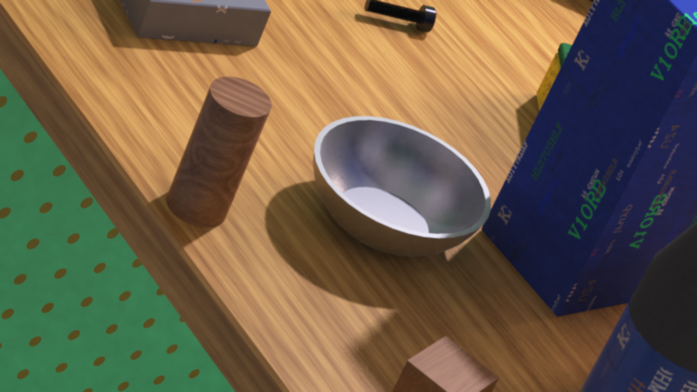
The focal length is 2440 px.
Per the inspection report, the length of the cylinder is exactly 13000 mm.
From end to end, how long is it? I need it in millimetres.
13000 mm can't be right. It looks like about 76 mm.

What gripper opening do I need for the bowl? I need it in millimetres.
91 mm

